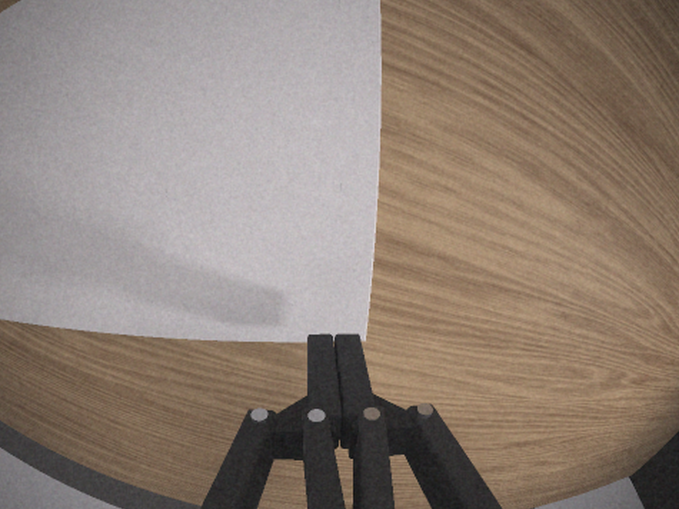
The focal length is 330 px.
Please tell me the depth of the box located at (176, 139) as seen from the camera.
roughly 9.8 cm
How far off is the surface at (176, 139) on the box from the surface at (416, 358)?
roughly 16.5 cm
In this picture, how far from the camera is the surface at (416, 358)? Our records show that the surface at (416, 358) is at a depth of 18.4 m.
It looks closer to 18.4 cm, so I'd double-check that 18.4 m.
